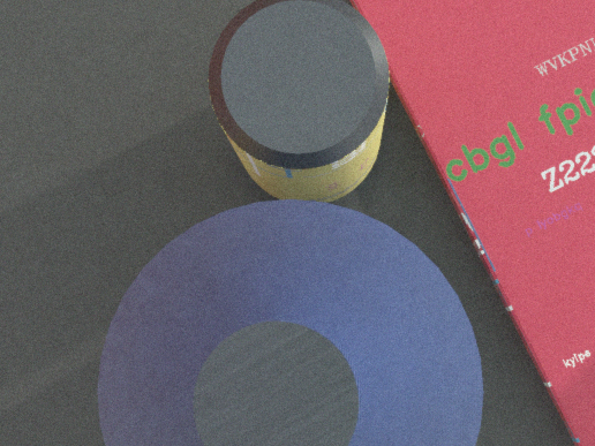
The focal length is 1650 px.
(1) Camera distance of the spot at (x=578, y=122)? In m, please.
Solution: 0.598 m.
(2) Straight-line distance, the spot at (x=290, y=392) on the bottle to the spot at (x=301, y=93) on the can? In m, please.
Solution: 0.195 m.
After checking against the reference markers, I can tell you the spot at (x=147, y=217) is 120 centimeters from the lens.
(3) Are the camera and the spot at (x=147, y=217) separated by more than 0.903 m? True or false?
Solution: True.
